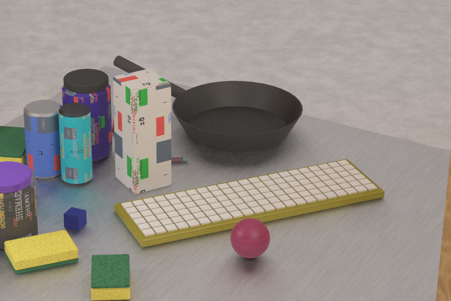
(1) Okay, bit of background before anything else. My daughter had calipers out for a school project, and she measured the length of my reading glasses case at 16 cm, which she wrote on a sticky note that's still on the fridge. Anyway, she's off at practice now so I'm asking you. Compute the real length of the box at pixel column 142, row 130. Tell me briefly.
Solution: 20 cm, roughly.
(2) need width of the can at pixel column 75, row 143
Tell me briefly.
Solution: 5 cm
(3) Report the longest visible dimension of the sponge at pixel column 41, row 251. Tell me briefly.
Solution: About 10 cm.
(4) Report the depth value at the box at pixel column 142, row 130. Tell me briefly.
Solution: Maybe 221 cm.
